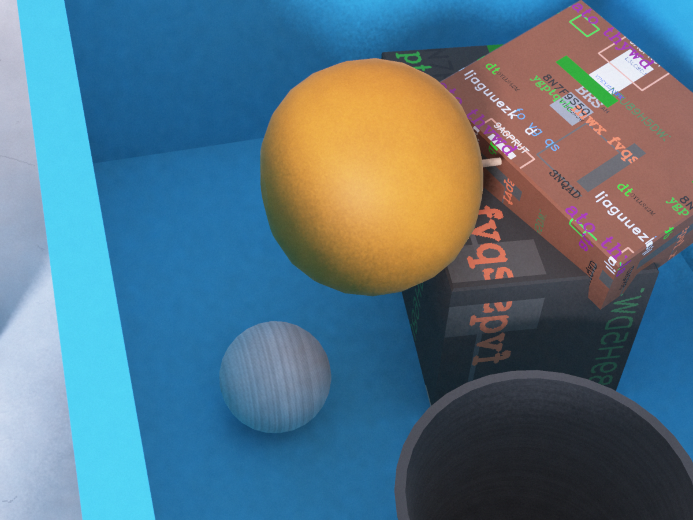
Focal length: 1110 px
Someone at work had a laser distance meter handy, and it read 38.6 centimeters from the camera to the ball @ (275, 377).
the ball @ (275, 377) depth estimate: 38.6 centimeters
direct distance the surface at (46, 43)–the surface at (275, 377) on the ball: 14.6 centimeters
